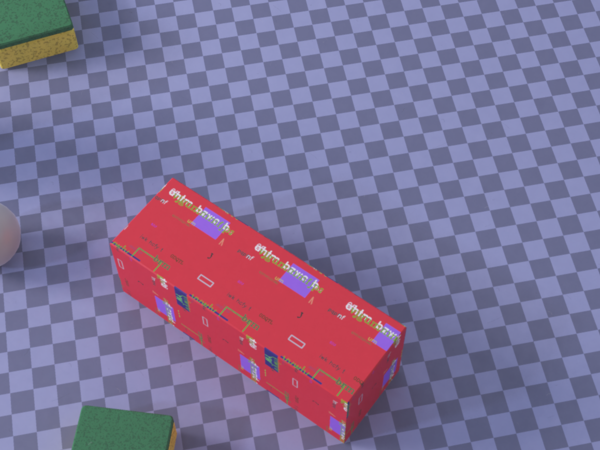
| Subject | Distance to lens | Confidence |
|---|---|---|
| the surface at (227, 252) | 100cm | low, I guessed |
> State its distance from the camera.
74.1cm
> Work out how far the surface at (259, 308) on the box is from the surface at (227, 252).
4.6cm
